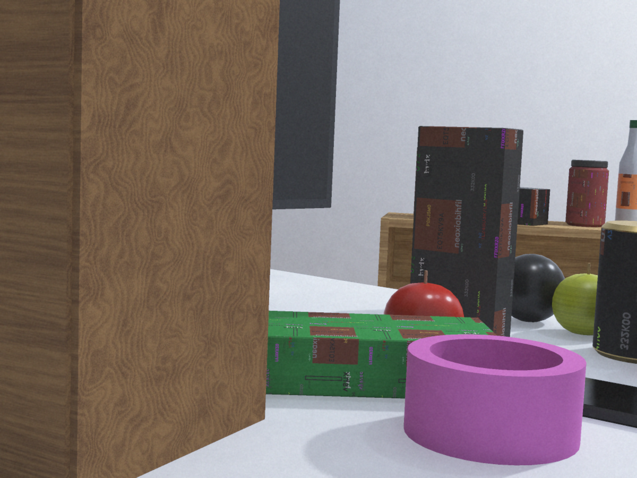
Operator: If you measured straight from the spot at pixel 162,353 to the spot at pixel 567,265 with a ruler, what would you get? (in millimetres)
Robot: 1683 millimeters
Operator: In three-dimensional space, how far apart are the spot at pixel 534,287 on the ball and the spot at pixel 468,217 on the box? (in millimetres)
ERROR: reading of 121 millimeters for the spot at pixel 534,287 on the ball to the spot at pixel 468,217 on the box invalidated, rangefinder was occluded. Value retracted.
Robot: 127 millimeters
